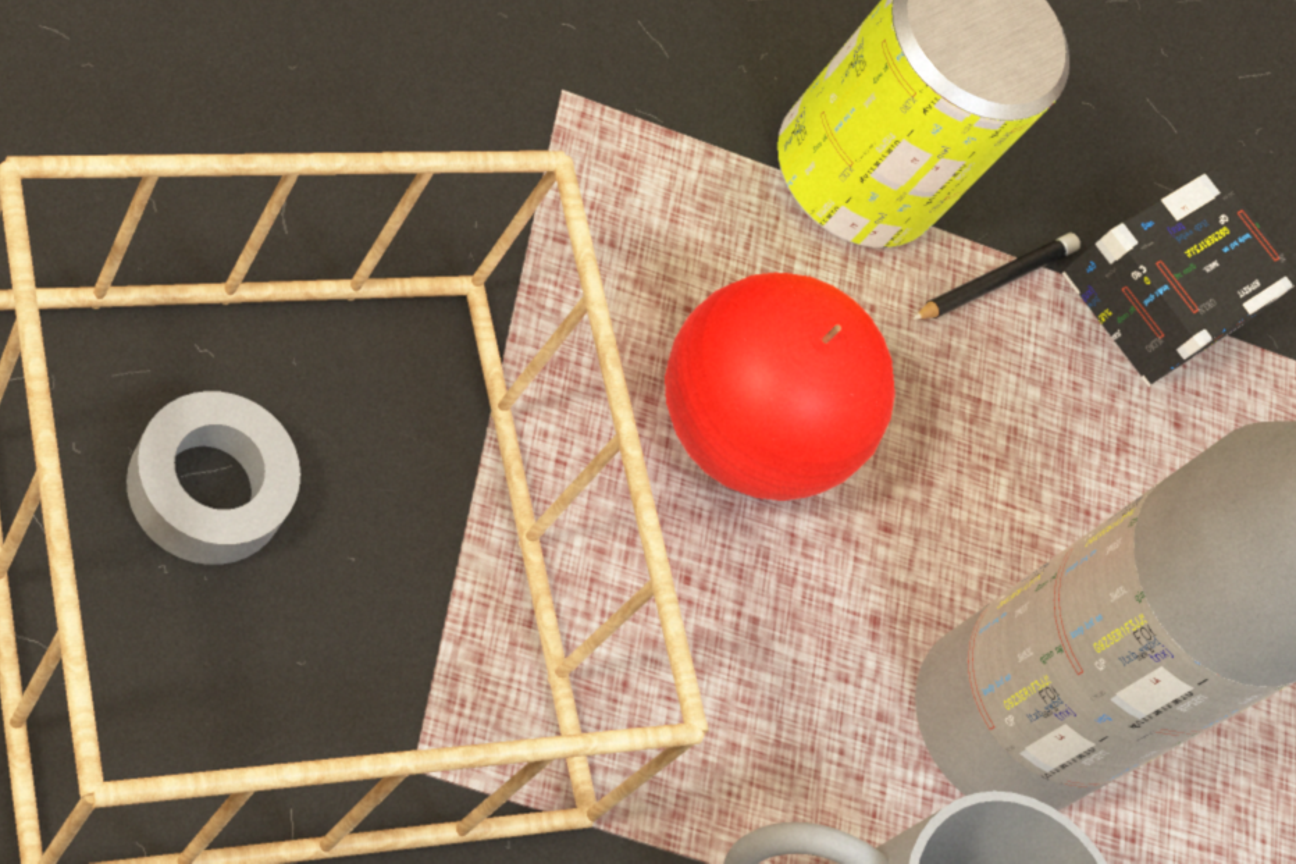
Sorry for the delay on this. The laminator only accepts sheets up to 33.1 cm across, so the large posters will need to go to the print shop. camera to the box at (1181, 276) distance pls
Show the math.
Actual size: about 7.6 cm
Edges: (1107, 330), (1253, 218)
Apparent size = sqrt((1253 - 1107)^2 + (330 - 218)^2) = 184 px
Focal length: about 2540 px
Depth = focal length * actual size / apparent size = 2540 * 7.6 / 184 = 104.9 cm
